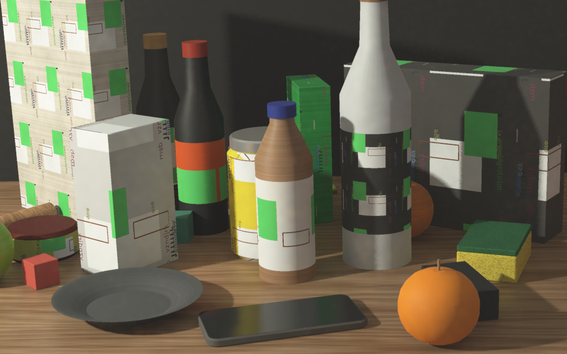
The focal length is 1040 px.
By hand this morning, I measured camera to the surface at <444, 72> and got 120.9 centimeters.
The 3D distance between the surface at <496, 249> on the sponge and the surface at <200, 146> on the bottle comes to 37.4 centimeters.
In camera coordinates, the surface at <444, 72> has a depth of 120.9 centimeters.
